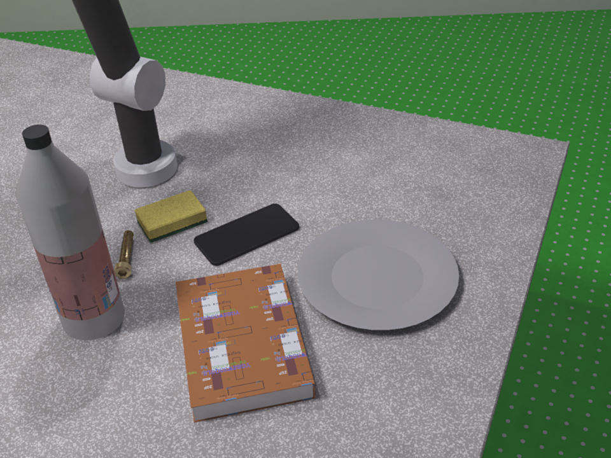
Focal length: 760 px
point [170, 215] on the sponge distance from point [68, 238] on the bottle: 286 millimeters
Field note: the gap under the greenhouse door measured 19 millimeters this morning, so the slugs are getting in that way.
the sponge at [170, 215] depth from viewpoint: 1205 millimeters
